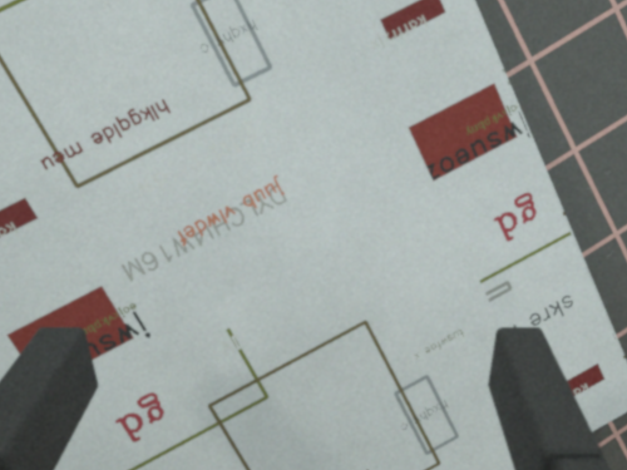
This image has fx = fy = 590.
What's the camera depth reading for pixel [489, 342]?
6 inches

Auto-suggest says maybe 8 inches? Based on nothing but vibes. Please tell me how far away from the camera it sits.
6 inches

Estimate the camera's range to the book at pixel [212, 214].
6 inches

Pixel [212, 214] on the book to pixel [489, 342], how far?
3 inches

